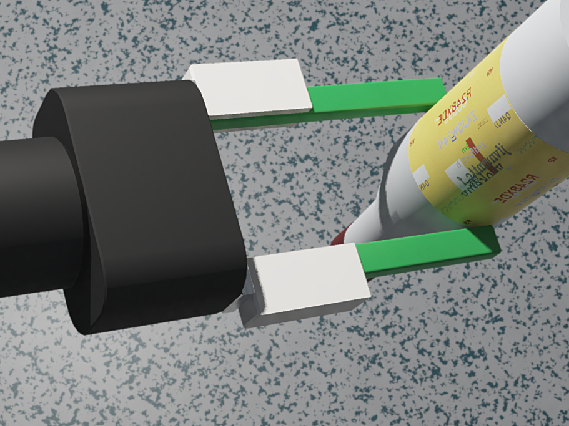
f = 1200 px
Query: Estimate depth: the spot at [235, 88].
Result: 0.493 m
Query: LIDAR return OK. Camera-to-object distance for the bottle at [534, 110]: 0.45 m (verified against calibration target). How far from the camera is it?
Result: 0.45 m
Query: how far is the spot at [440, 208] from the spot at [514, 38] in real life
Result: 0.09 m
